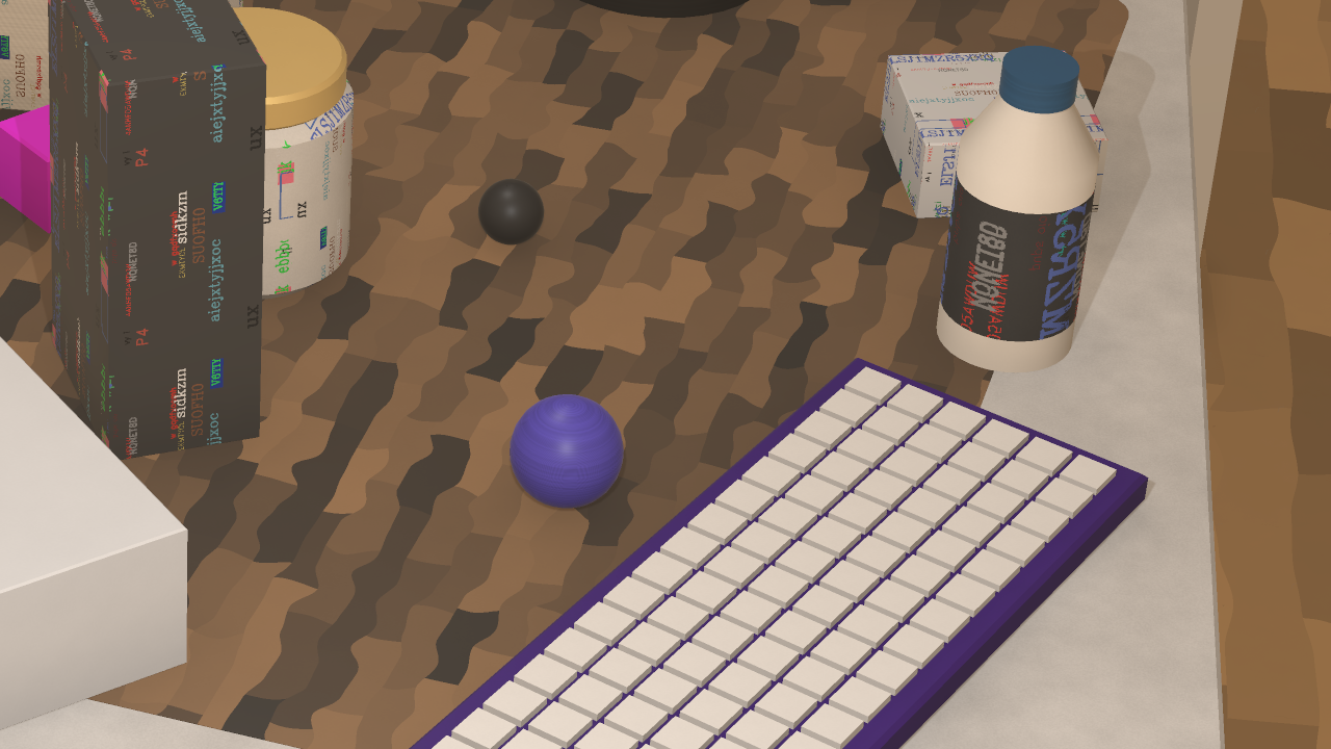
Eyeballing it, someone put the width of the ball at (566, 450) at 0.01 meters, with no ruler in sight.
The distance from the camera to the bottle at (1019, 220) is 1.67 meters.
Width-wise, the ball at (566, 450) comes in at 0.04 meters.
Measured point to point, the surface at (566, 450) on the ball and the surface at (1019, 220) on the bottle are 0.21 meters apart.
